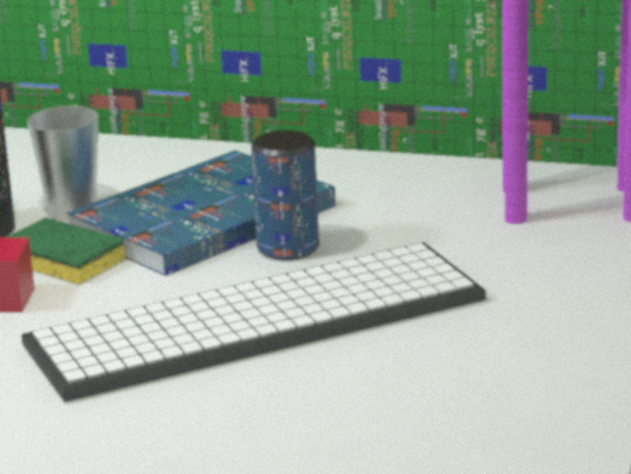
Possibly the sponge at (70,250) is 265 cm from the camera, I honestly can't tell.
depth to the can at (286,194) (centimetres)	200
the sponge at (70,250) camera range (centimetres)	202
